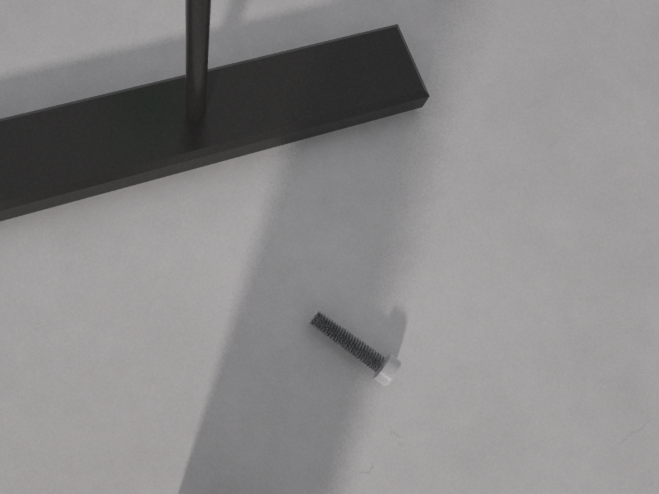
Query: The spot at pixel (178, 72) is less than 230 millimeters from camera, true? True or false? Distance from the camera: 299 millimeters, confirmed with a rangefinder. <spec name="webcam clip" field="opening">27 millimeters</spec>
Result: False.
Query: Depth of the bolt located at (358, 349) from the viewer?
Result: 270 millimeters.
